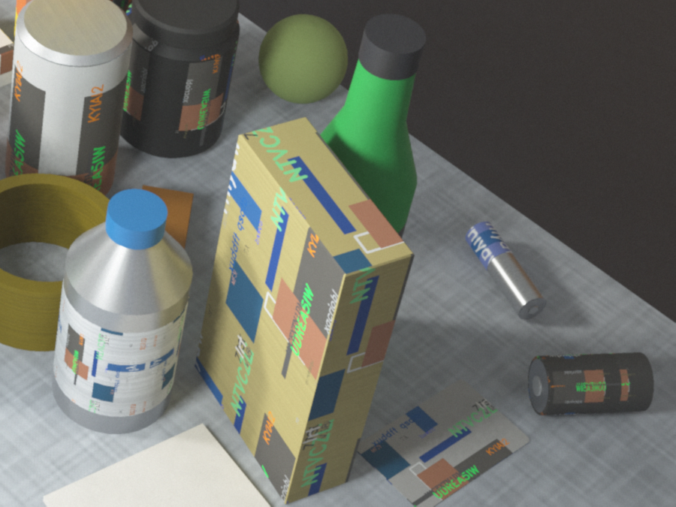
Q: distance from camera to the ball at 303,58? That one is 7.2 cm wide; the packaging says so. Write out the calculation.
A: Real size = 7.2 cm (your figure)
Edges: (258, 58), (347, 58)
Size in the image = 347 - 258 = 89 px
Focal length ≈ 1950 px
Distance from the camera = focal length × real size / size in the image = 1950 × 7.2 / 89 = 157.8 cm
